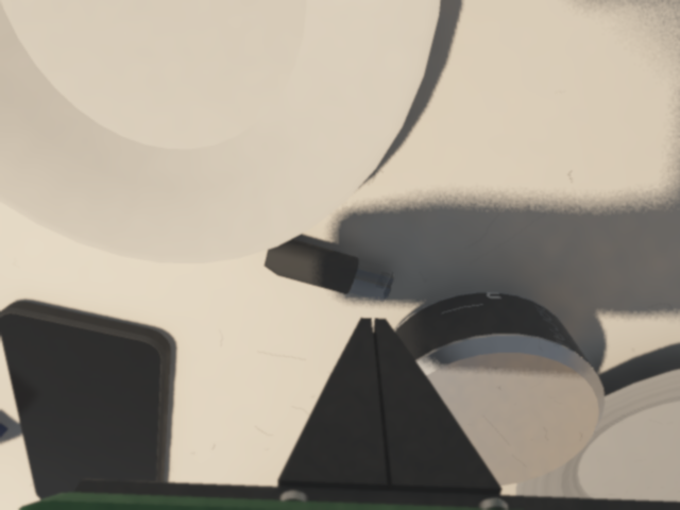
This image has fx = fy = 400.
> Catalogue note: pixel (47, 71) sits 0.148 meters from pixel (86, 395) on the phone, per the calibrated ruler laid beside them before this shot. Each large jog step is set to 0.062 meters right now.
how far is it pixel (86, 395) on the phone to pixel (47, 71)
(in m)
0.148
